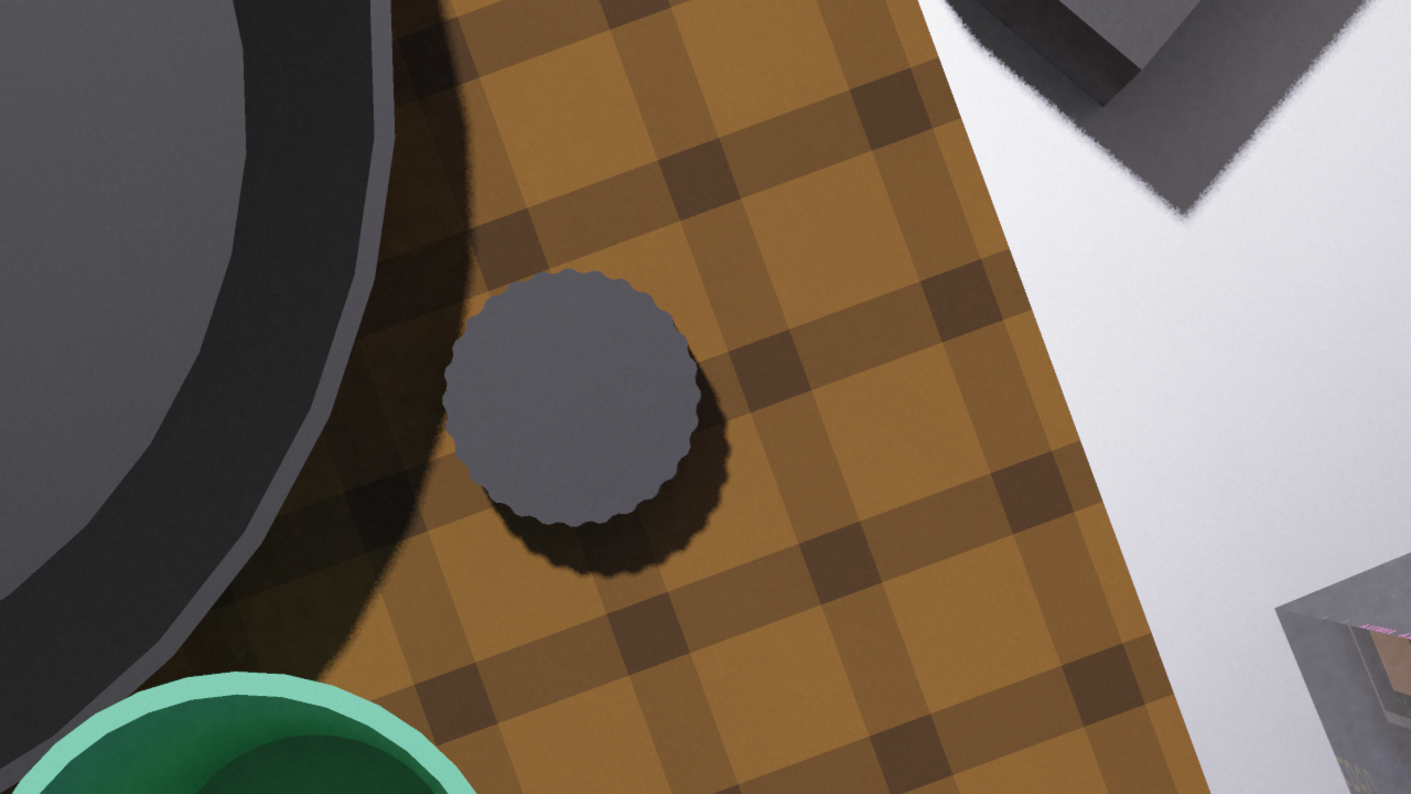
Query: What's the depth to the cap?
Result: Roughly 56.1cm.
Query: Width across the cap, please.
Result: Roughly 3.8cm.
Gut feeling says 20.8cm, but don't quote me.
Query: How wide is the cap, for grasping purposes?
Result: Roughly 3.8cm.
